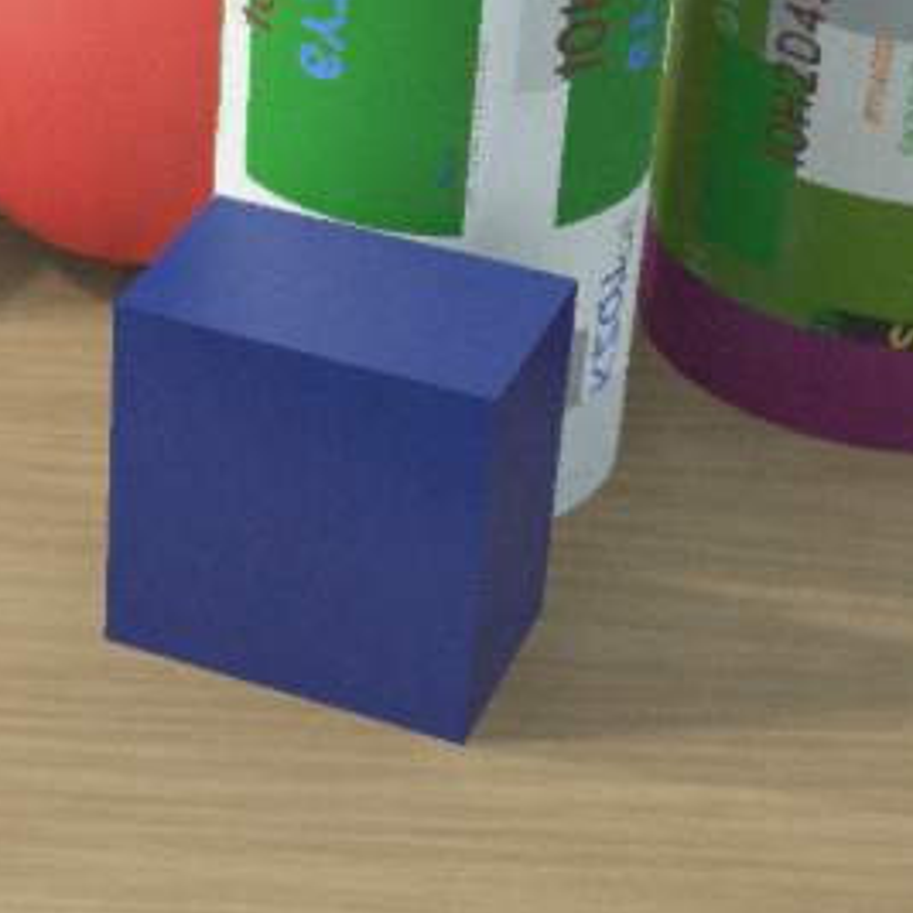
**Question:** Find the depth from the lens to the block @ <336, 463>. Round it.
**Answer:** 31 centimetres.

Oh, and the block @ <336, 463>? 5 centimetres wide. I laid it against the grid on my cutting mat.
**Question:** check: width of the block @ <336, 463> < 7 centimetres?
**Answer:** Yes.

